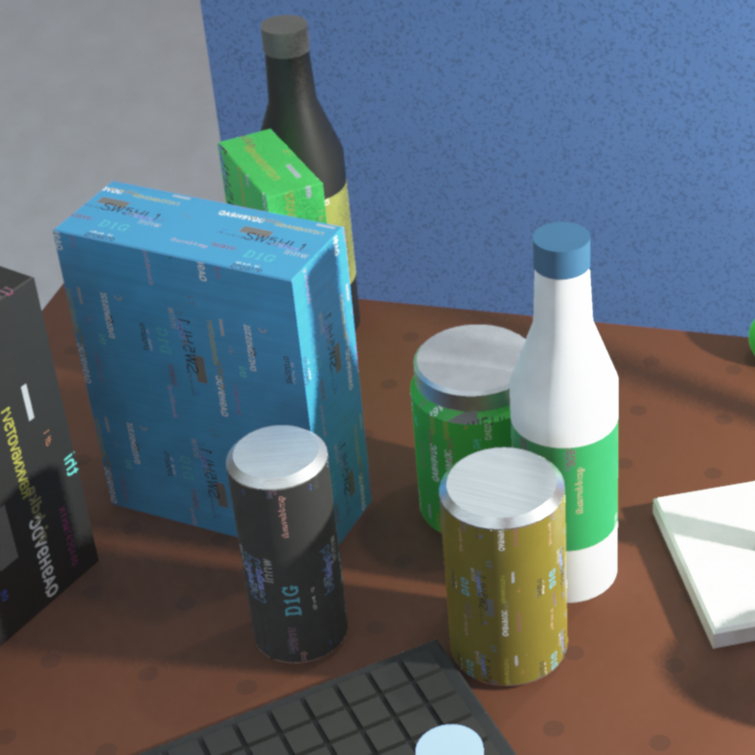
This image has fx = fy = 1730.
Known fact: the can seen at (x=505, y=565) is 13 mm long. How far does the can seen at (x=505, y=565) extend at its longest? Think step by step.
13 mm can't be right, so I'll go by the picture.
Depth ≈ 93.6 cm
Endpoints: (501, 447), (505, 685)
Span in pixels = sqrt((505 - 501)^2 + (685 - 447)^2) = 238 px
True span = depth * span in pixels / focal length = 93.6 * 238 / 1730 = 12.9 cm
